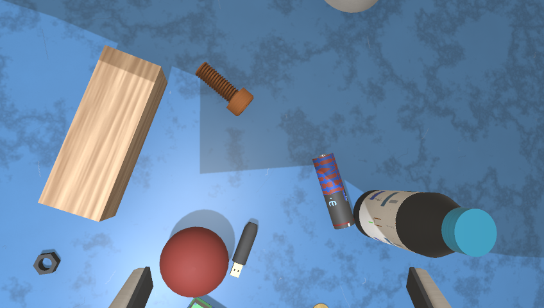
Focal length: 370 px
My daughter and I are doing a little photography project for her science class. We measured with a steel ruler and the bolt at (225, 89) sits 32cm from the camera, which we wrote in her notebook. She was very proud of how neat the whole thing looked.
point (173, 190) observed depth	32.2cm
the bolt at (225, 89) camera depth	32cm
